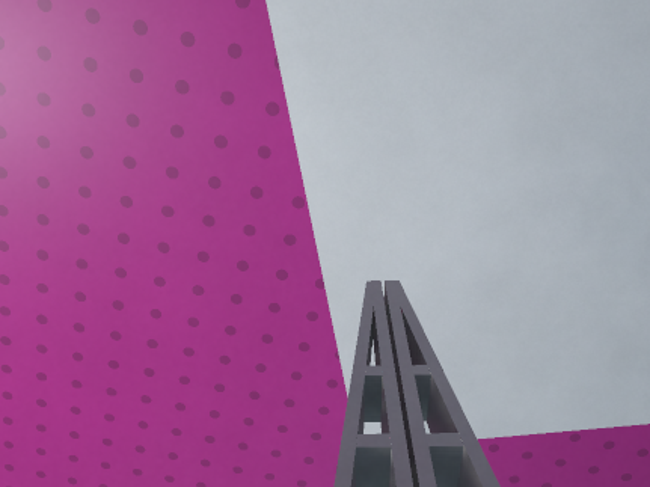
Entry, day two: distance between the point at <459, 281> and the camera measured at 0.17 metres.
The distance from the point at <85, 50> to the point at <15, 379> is 0.12 metres.
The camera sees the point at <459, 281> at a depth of 0.17 metres.
